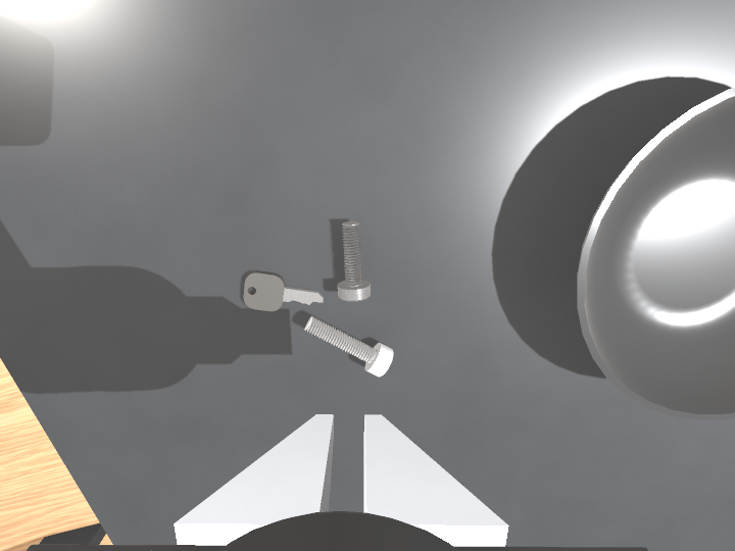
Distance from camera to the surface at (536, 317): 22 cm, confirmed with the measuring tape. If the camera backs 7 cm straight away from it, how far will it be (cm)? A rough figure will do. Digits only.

29

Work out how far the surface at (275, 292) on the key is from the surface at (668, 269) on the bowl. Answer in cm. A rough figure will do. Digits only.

19

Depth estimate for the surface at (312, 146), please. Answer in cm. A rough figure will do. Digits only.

19

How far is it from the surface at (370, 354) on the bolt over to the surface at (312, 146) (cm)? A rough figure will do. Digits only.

10

